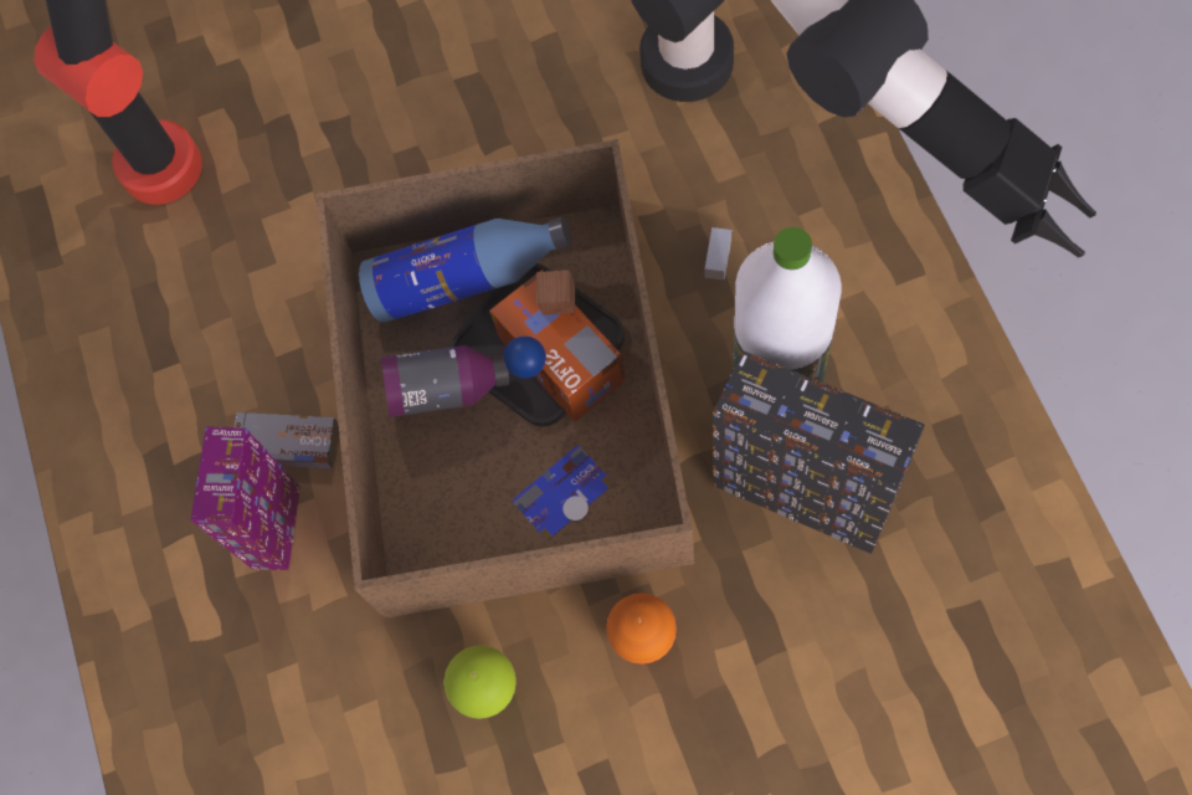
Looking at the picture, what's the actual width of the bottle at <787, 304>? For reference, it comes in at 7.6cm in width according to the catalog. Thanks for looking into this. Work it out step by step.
Physical span: about 7.6 cm (given)
Answer: 7.6 cm
